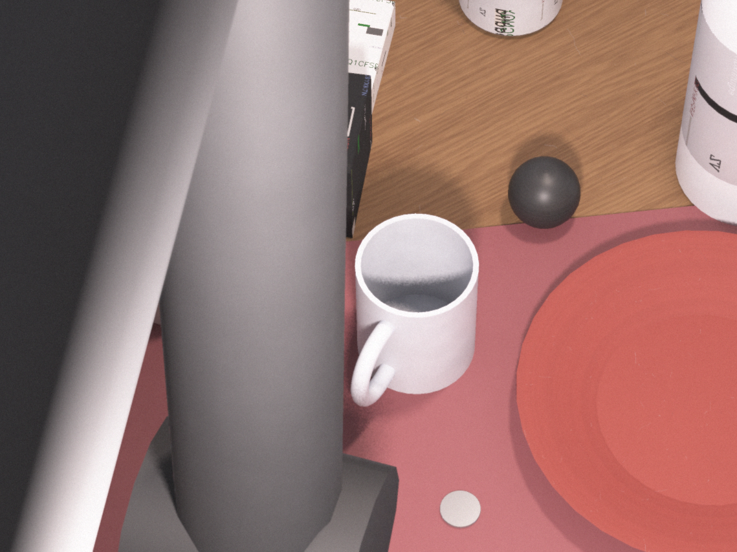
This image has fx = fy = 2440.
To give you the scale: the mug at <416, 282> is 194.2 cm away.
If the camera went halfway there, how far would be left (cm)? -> 97.1
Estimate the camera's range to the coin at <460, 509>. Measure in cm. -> 185.5
